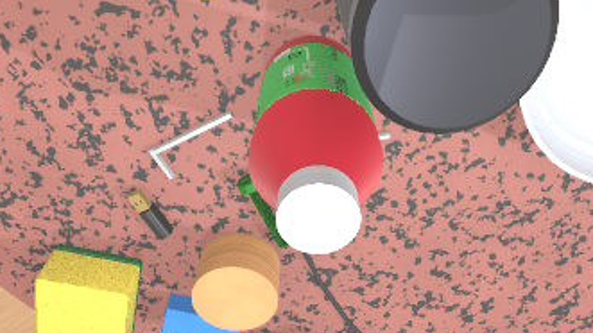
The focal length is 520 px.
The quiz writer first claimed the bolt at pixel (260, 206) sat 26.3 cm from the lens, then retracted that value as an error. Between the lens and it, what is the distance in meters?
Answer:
0.328 metres
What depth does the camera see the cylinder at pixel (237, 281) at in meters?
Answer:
0.324 metres
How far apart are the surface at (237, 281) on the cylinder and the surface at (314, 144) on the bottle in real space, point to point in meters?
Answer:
0.159 metres
